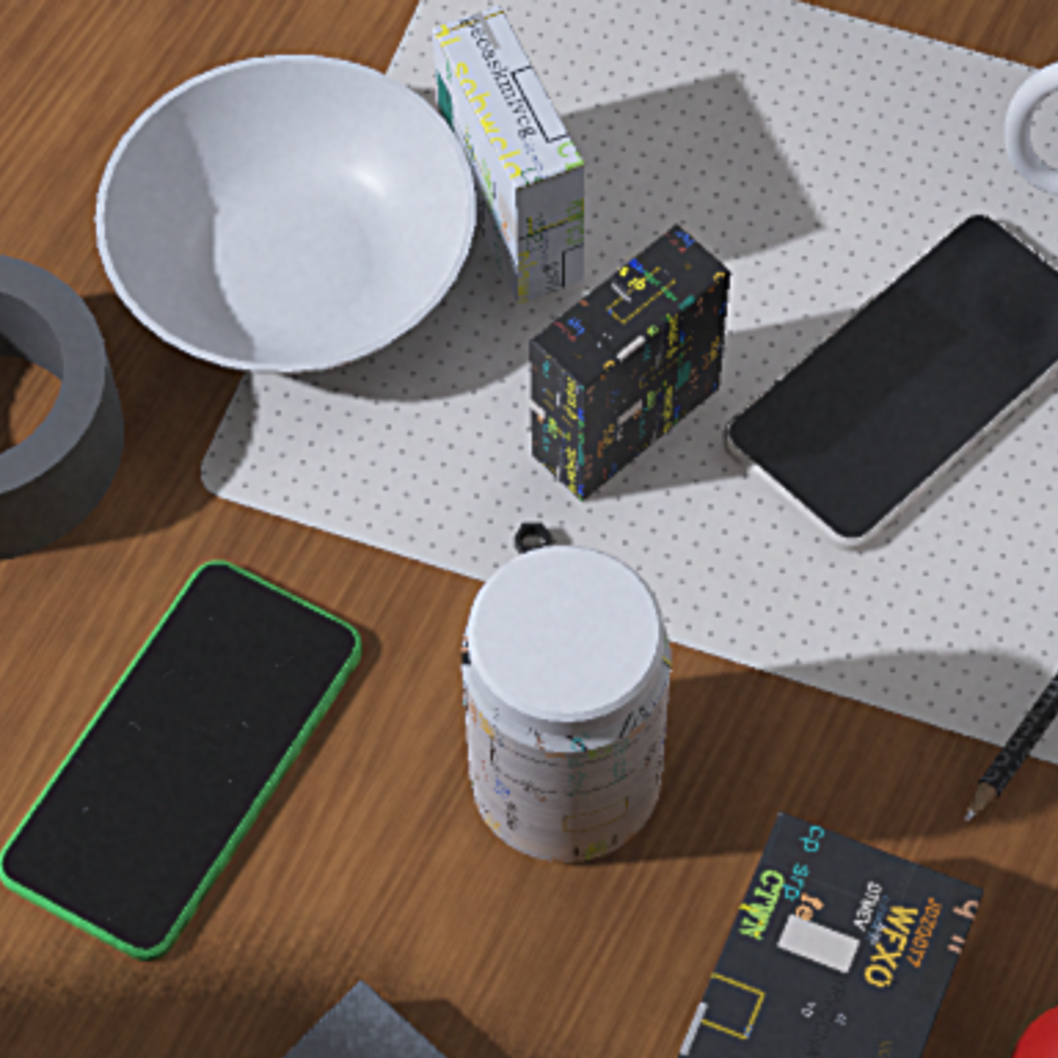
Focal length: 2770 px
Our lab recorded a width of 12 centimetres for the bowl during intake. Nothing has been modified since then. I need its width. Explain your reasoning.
Real size: about 12.0 cm (given)
No estimate is needed, so the answer is 12.0 cm.
